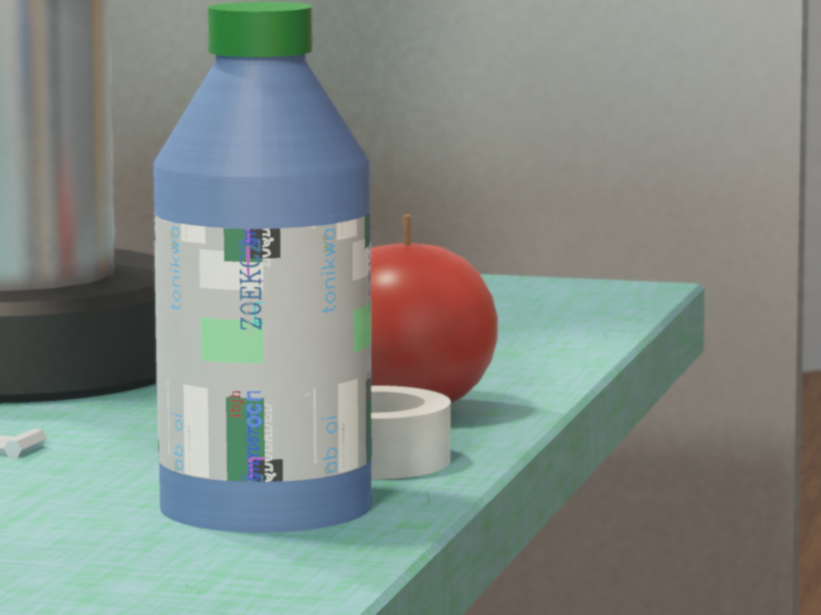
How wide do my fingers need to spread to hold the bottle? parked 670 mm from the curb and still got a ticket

62 mm

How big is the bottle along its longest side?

152 mm

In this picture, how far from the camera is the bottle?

922 mm

